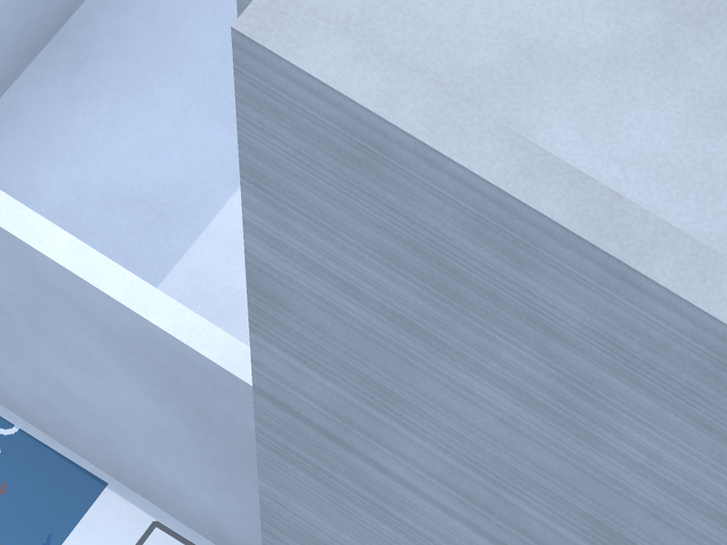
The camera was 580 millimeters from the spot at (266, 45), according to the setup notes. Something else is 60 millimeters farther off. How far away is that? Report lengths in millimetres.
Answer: 640 millimeters
